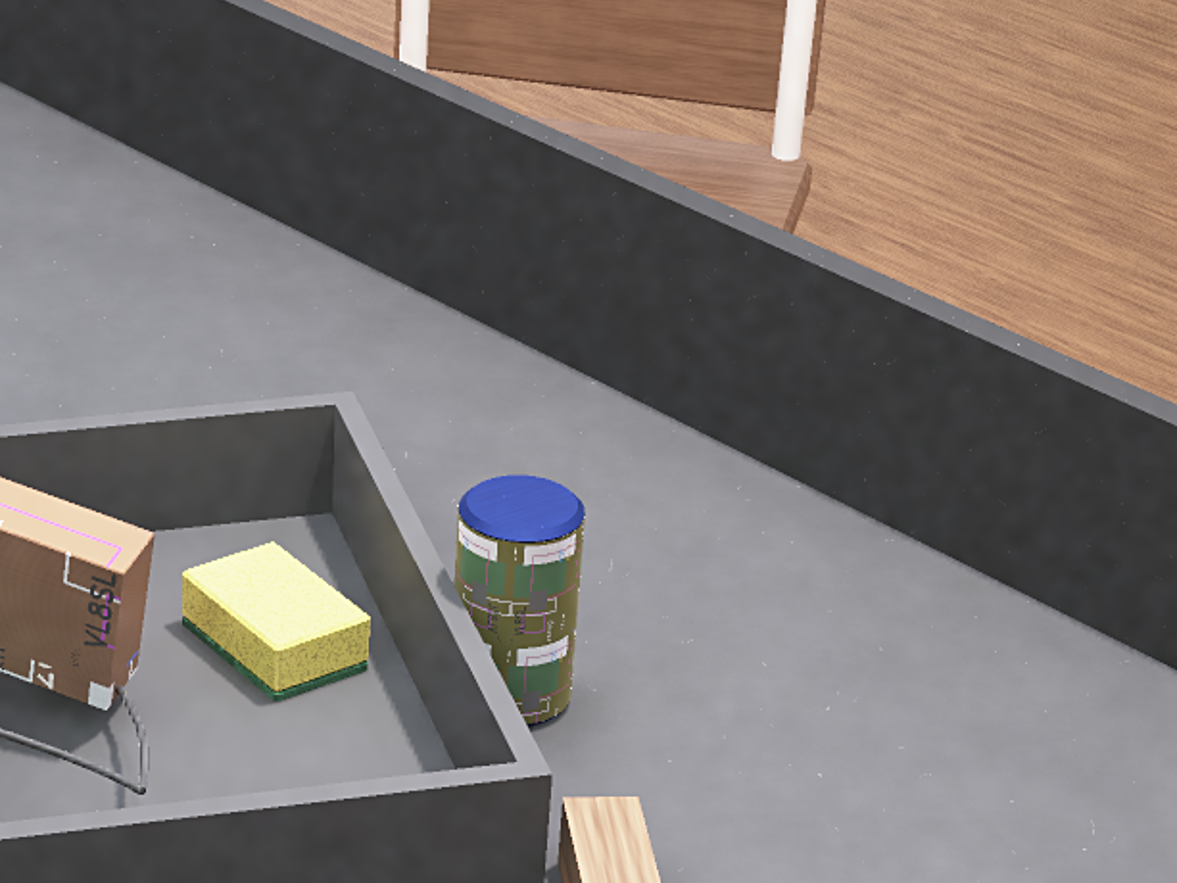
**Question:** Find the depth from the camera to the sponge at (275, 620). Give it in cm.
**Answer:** The sponge at (275, 620) sits about 186 centimeters away.

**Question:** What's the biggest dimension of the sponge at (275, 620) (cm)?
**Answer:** About 10 centimeters, I think.

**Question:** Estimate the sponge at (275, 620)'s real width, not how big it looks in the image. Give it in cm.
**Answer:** Probably around 7 centimeters.

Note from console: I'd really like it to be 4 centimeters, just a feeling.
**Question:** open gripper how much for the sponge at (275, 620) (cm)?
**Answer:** It's about 7 centimeters across.

